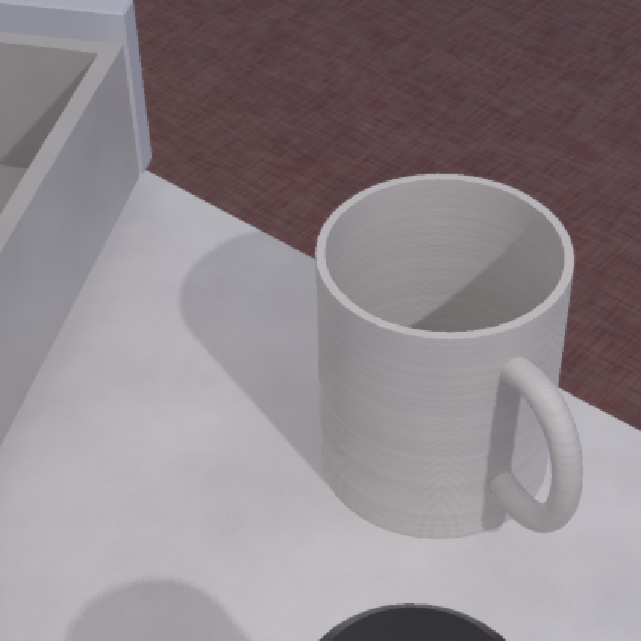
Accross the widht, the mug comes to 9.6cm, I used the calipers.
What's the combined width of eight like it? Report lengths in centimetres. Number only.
76.8
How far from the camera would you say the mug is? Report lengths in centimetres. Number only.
55.8
